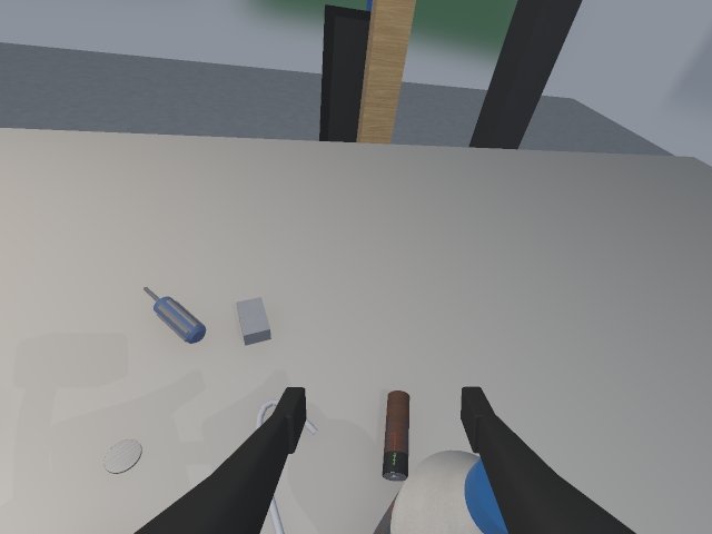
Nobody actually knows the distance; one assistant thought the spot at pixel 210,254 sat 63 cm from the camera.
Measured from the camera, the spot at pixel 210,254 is 47 cm away.
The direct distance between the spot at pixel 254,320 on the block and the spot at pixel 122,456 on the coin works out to 15 cm.
